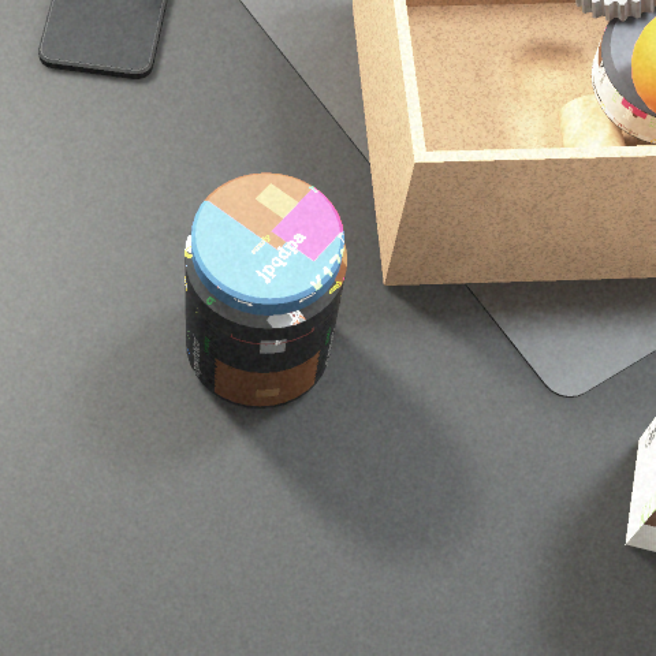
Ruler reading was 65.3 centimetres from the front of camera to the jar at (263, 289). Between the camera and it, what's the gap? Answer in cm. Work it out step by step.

Depth = 65.3 cm (as stated)
Answer: 65.3 cm
